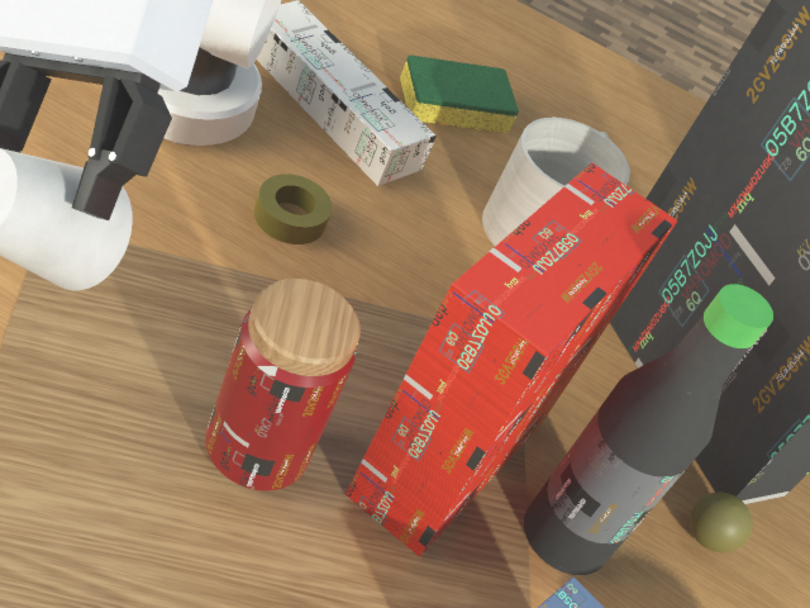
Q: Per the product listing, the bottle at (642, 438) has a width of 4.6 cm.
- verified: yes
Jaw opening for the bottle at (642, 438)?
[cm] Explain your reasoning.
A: Real size = 4.6 cm, as given
Answer: 4.6 cm
